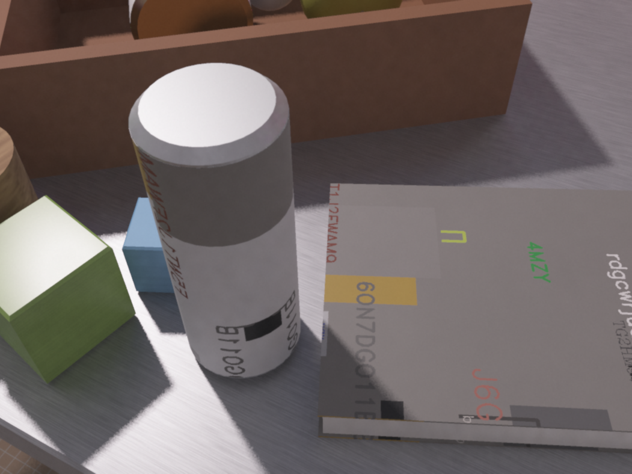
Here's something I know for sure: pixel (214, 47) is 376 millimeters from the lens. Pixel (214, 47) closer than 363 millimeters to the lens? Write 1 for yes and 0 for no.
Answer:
0
